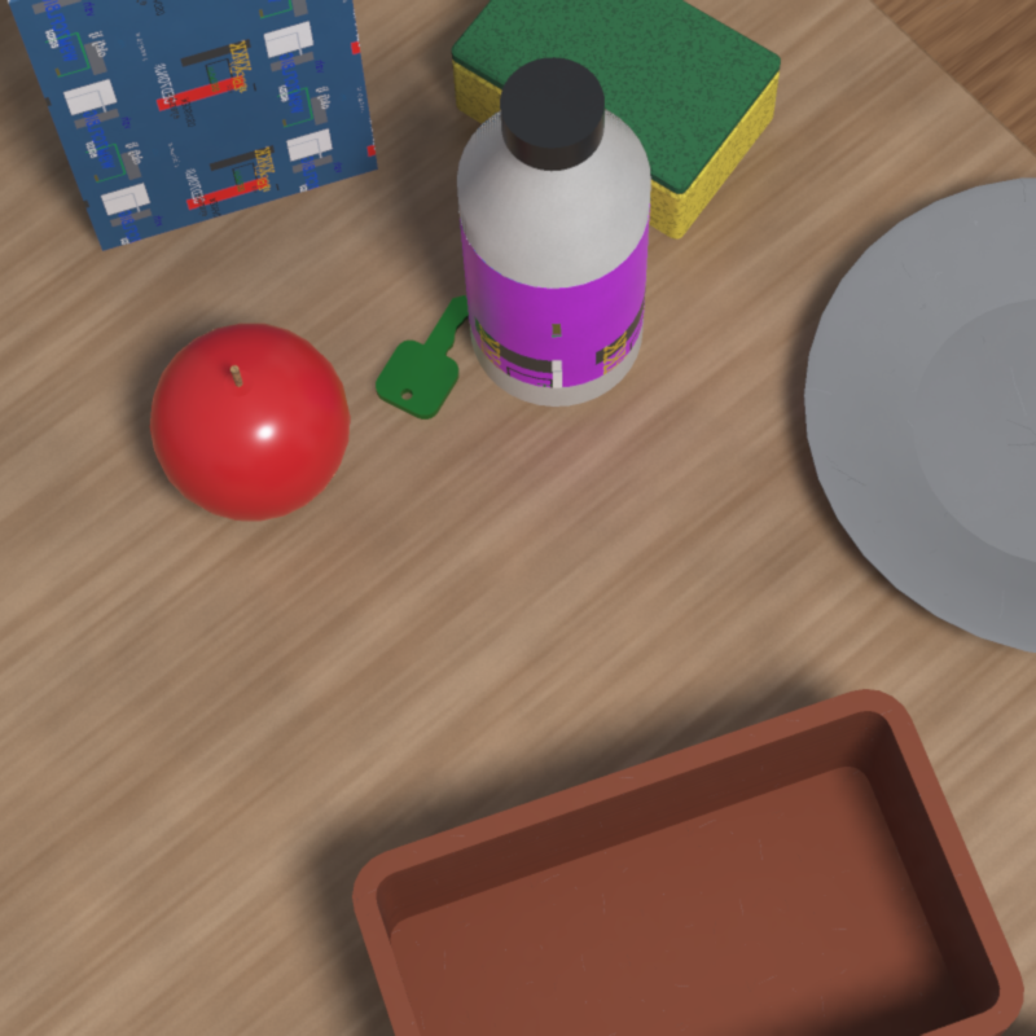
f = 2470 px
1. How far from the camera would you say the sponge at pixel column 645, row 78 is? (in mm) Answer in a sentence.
It's roughly 830 mm from the lens.
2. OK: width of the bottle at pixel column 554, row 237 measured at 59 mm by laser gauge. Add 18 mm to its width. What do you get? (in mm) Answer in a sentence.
It works out to 77 mm.
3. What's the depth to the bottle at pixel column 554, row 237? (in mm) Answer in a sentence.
The depth is 763 mm.
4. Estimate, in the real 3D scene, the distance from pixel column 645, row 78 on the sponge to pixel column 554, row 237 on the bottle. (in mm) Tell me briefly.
Straight line: 132 mm.
